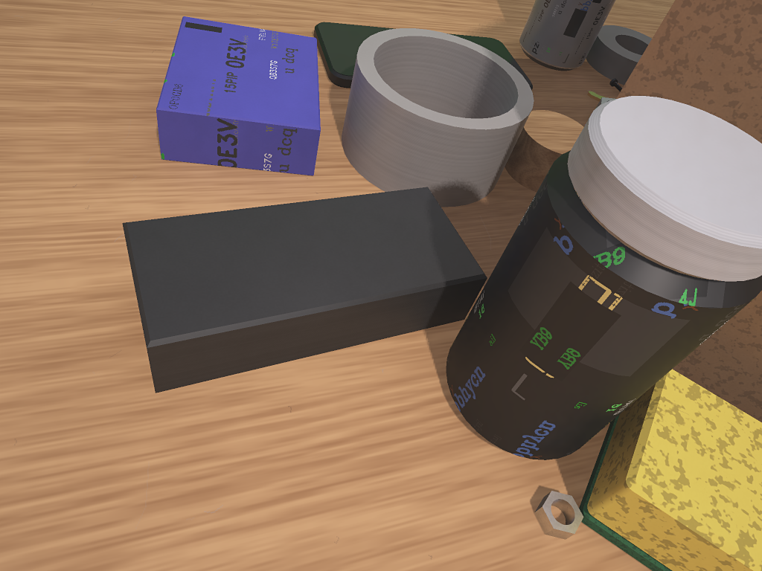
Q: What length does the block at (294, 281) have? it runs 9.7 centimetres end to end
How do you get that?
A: Actual size ~ 9.7 cm, as given
No estimate is needed, so the answer is 9.7 cm.
